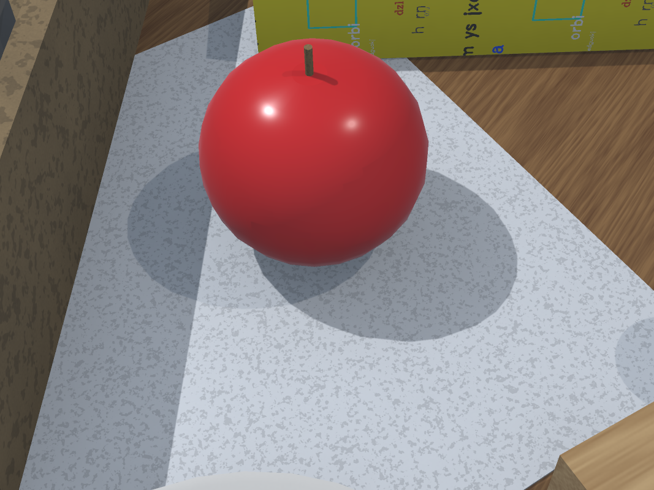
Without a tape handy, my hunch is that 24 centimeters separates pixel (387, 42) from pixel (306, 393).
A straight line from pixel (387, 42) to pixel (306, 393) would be 16 centimeters long.
